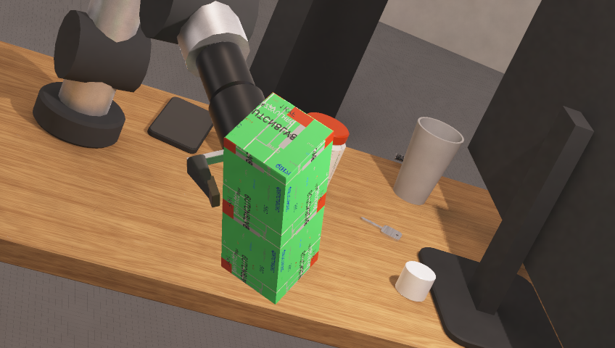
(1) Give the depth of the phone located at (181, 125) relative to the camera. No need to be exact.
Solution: 179 centimetres
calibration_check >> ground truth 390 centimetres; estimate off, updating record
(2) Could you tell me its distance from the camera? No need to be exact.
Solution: 390 centimetres
